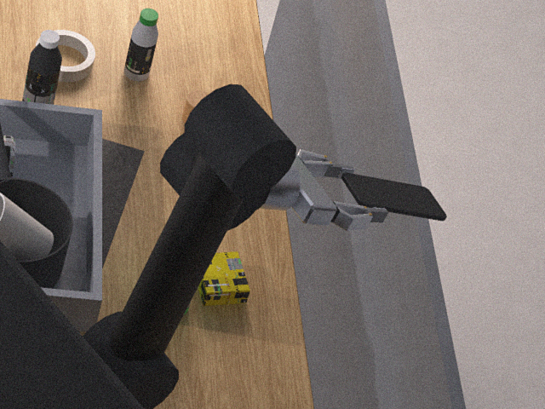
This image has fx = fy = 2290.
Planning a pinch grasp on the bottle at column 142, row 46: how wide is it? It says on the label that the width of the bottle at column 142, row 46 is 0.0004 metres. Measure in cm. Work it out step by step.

0.0004 metres can't be right, so I'll go by the picture.
Distance from the camera ~ 378.0 cm
Edges: (130, 42), (155, 47)
Size in pixels = sqrt((155 - 130)**2 + (47 - 42)**2) = 25 px
True size = distance from the camera * size in pixels / focal length = 378.0 * 25 / 2290 = 4.1 cm
